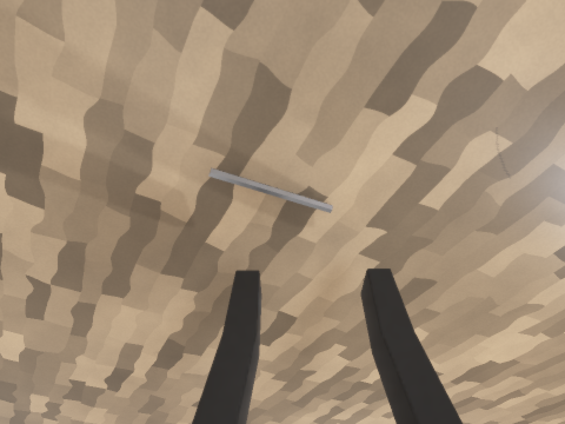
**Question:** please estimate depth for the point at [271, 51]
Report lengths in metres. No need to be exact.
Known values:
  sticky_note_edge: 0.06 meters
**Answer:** Approx. 0.09 meters

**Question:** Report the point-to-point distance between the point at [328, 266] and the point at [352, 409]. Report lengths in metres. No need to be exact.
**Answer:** Approx. 0.15 meters

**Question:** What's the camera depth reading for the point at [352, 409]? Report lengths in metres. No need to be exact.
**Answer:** Approx. 0.25 meters

